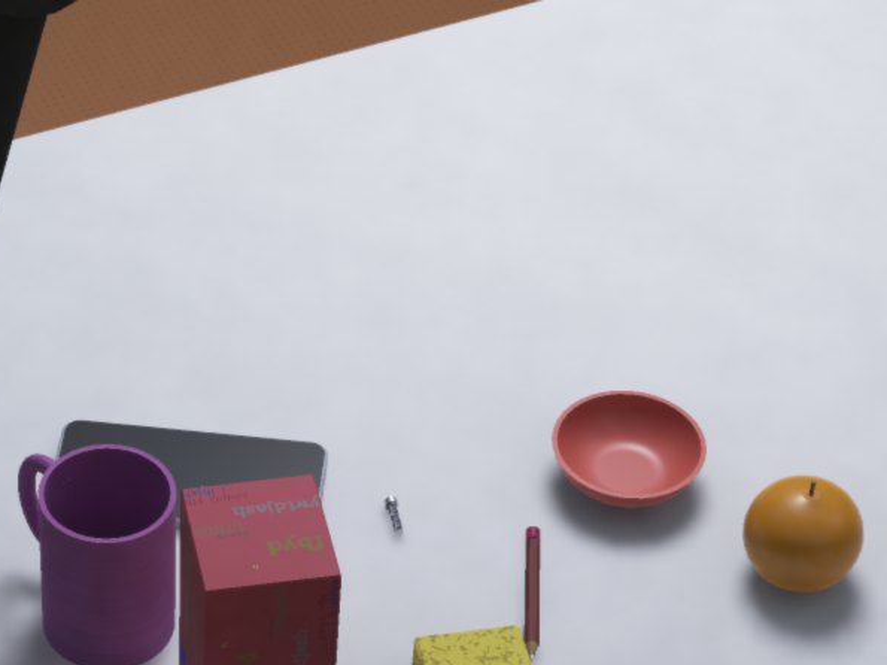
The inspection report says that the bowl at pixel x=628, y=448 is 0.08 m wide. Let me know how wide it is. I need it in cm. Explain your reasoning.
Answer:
Actual span = 8.0 cm (given)
Answer: 8.0 cm
